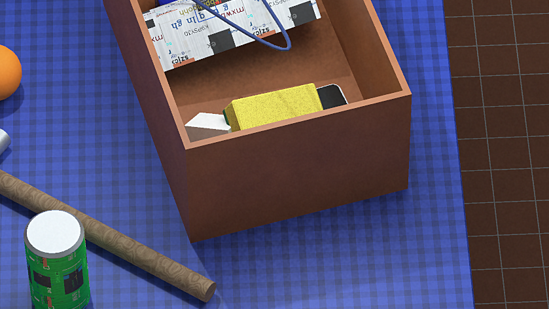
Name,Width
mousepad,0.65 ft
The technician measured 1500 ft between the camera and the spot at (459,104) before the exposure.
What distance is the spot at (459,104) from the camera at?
It looks closer to 14.6 ft, so I'd double-check that 1500 ft.
